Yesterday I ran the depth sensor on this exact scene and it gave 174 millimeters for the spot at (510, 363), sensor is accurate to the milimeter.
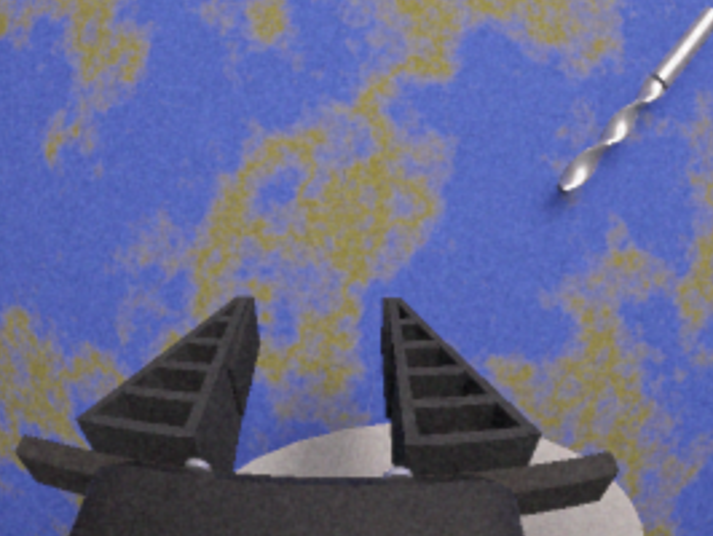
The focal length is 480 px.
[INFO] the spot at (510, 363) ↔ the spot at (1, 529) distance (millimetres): 307
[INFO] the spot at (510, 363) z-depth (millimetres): 174
